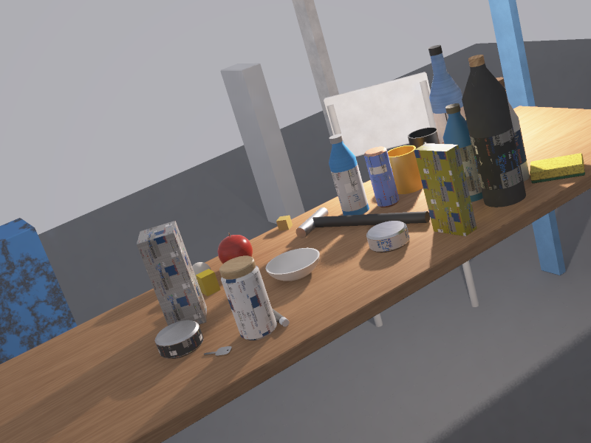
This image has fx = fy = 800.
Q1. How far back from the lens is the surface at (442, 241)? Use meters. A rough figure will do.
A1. around 1.6 m

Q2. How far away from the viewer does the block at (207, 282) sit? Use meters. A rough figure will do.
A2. around 1.7 m

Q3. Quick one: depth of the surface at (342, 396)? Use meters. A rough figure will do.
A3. around 2.8 m

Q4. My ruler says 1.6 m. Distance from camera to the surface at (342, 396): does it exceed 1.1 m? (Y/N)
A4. Y

